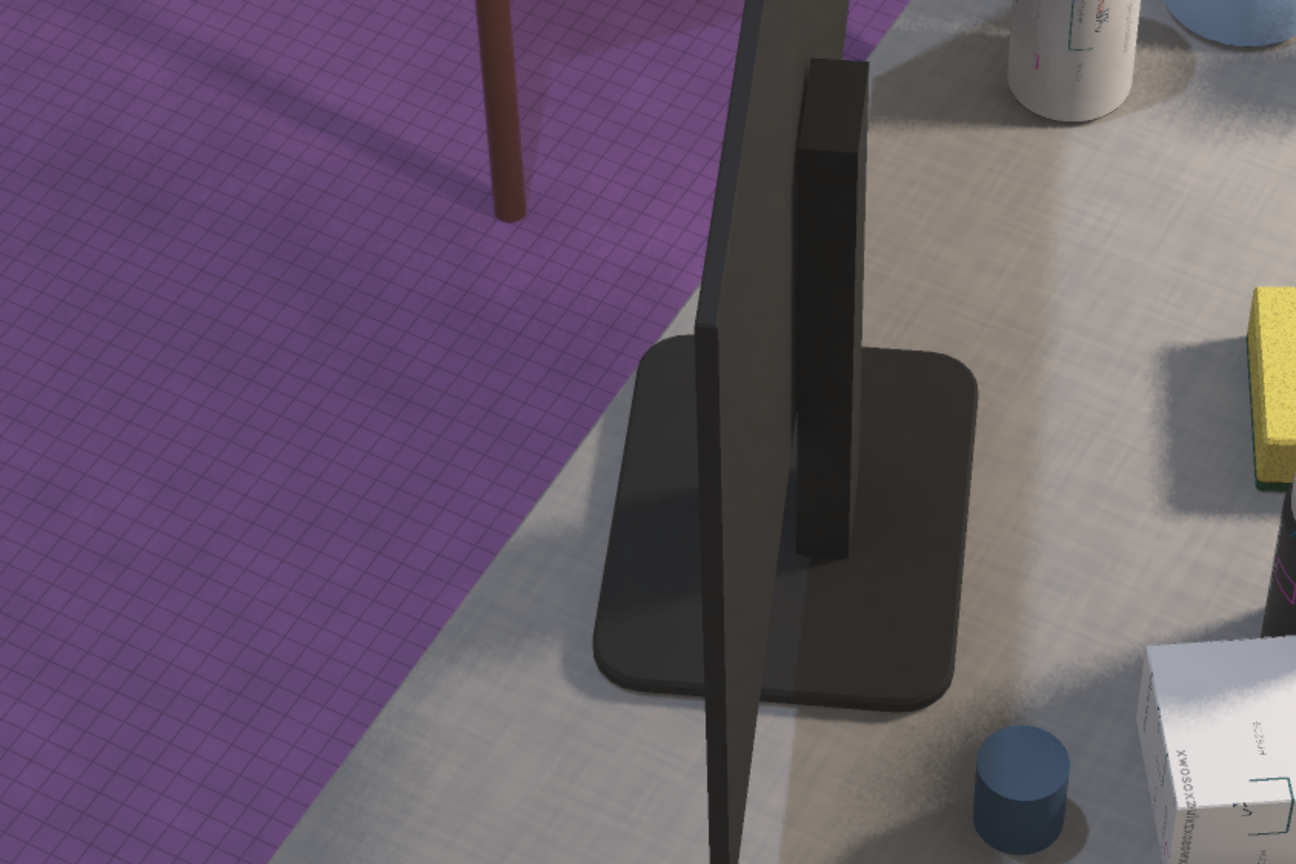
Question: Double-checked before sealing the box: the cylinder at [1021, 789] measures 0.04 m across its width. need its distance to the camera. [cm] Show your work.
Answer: True span = 4.0 cm (from the question)
Edges: (974, 786), (1066, 794)
Span in the image = sqrt((1066 - 974)^2 + (794 - 786)^2) = 92 px
Focal length: about 3590 px
Depth = focal length * true span / span in the image = 3590 * 4.0 / 92 = 156.1 cm
